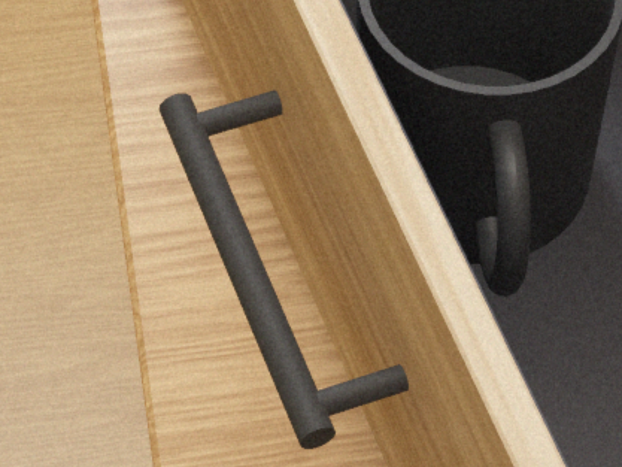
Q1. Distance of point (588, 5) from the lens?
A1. 0.751 m

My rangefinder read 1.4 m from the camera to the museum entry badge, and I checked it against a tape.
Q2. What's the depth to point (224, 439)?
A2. 0.749 m

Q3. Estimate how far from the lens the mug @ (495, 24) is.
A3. 0.791 m

